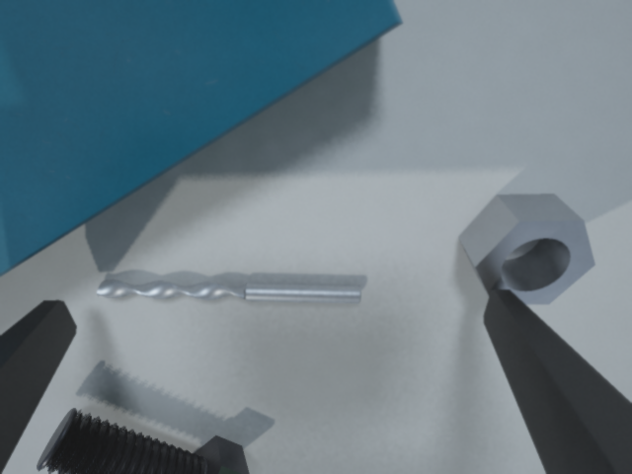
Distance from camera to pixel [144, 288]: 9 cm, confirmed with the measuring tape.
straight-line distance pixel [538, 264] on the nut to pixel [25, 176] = 9 cm
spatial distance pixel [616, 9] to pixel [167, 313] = 11 cm
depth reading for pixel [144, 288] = 9 cm
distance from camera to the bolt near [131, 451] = 11 cm
